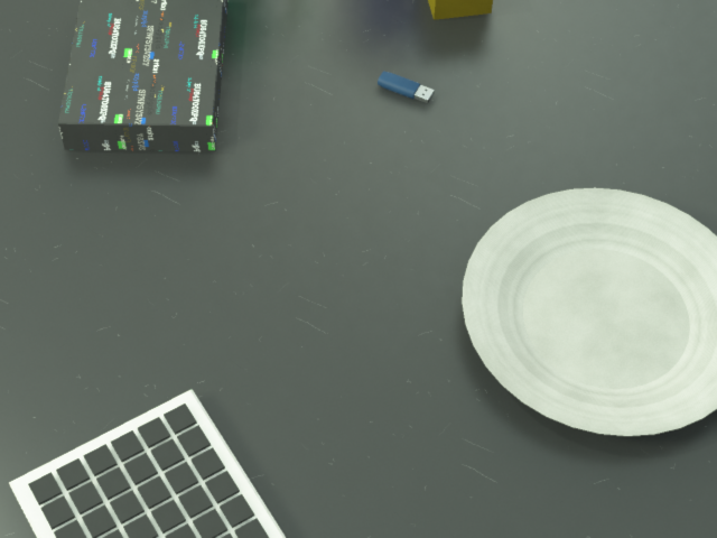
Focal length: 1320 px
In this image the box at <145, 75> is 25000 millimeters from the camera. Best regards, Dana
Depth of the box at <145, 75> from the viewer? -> It looks closer to 1010 millimeters, so I'd double-check that 25000 millimeters.
